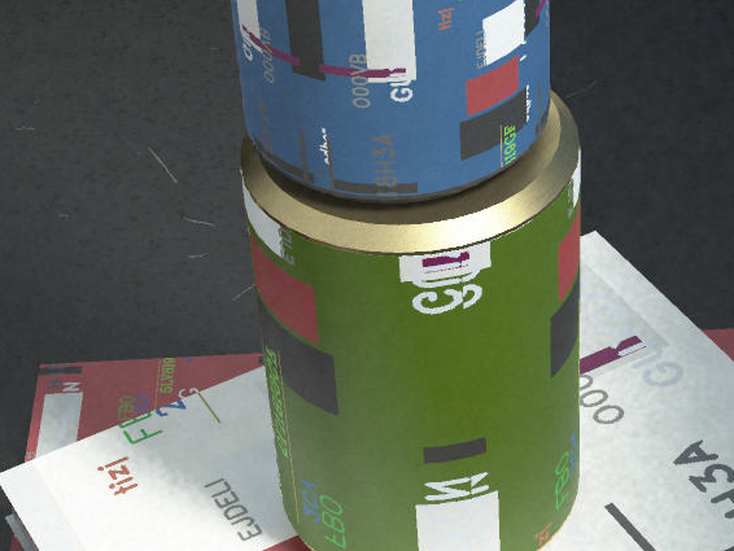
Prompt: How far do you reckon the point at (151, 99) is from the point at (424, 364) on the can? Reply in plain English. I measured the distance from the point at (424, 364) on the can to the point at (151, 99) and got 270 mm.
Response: It comes to 270 mm.

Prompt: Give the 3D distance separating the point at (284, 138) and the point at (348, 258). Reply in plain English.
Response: I get 27 mm.

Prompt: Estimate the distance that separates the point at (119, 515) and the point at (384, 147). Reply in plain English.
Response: I get 141 mm.

